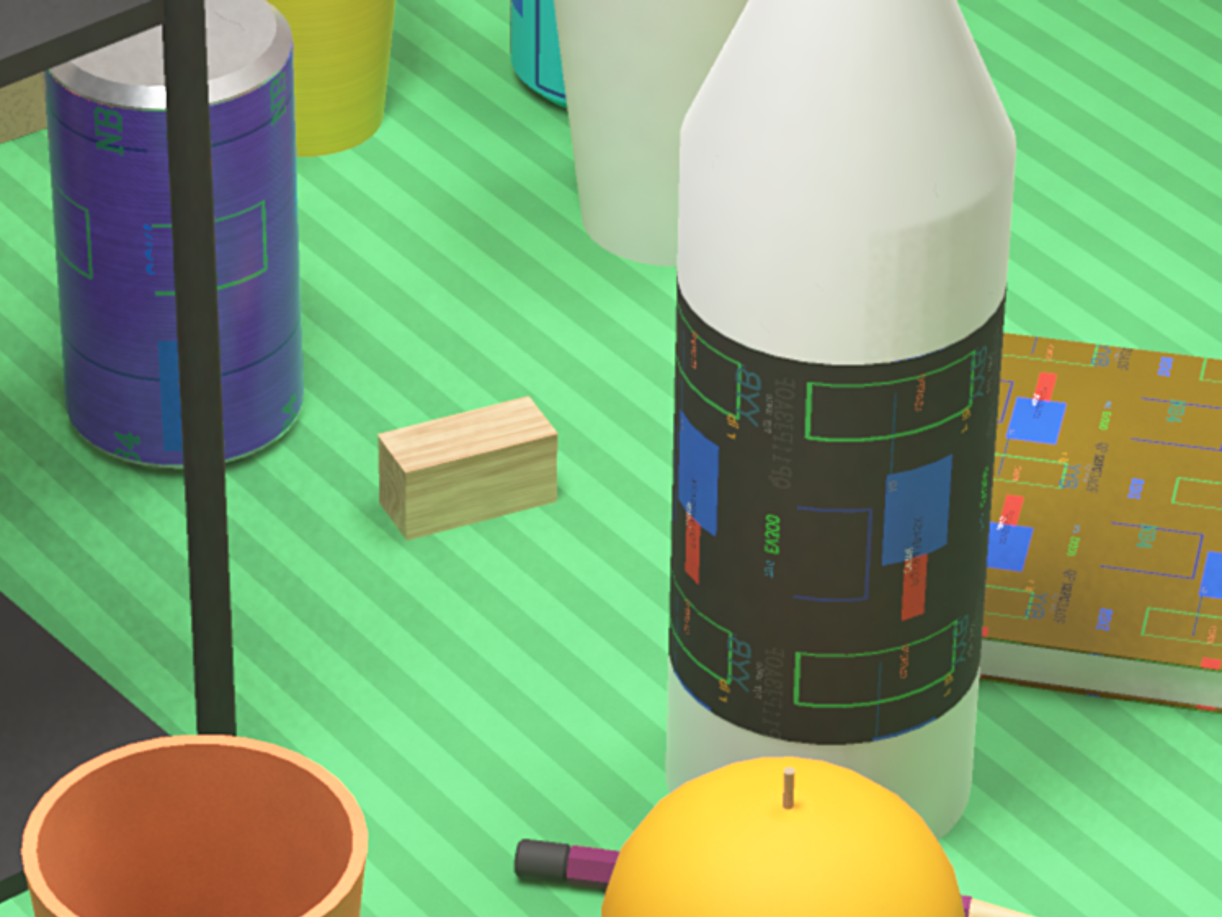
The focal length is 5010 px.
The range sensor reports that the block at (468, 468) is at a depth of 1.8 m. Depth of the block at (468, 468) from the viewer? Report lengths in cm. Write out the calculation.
Distance ≈ 180.0 cm (from the question)
Answer: 180.0 cm
